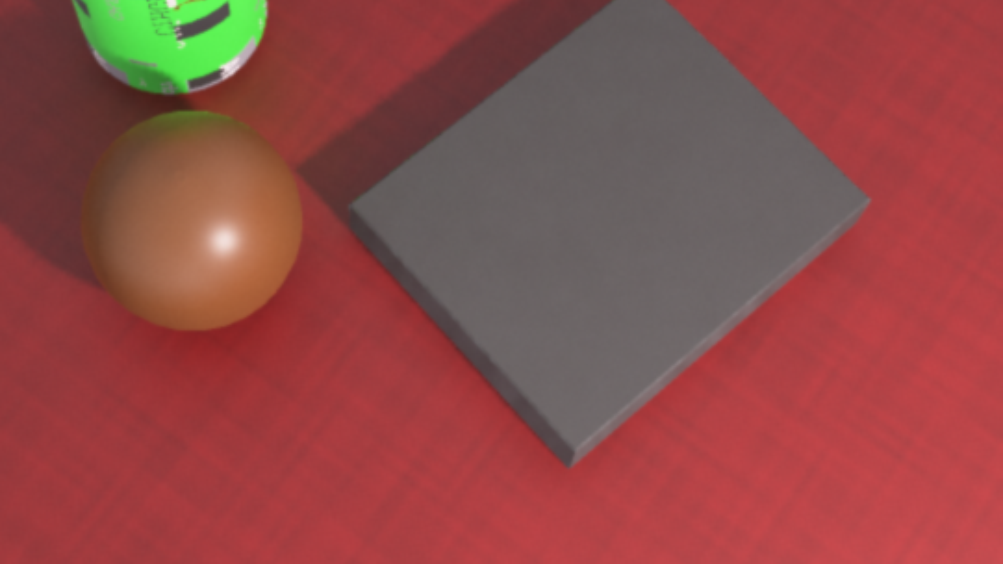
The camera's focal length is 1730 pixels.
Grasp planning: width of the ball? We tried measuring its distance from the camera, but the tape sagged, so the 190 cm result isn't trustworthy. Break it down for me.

Depth ≈ 51.3 cm
Endpoints: (80, 220), (301, 220)
Apparent size = 301 - 80 = 221 px
Real size = depth * apparent size / focal length = 51.3 * 221 / 1730 = 6.6 cm
